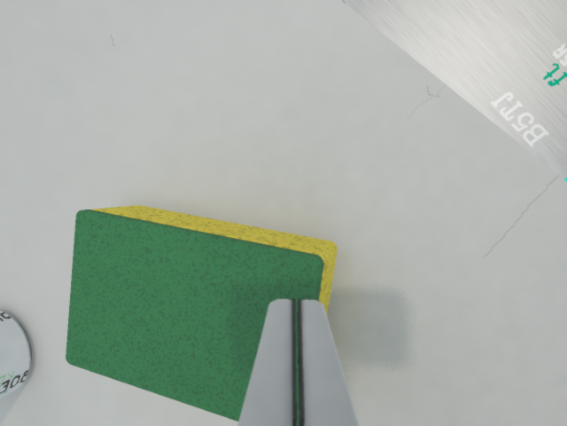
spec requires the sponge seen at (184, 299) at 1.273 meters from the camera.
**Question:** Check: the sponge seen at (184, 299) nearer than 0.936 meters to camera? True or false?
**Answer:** true

